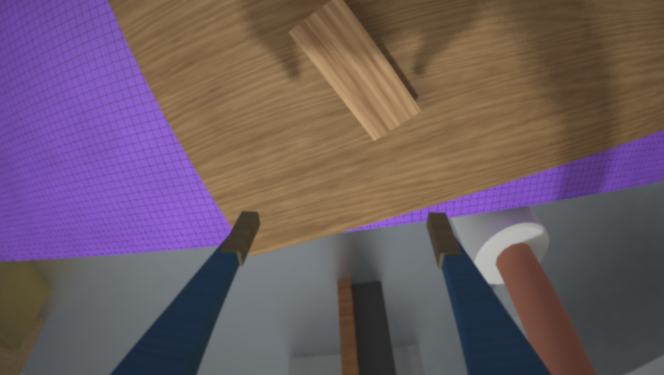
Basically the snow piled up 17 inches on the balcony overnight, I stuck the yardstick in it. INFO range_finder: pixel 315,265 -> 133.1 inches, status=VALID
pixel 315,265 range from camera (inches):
133.1
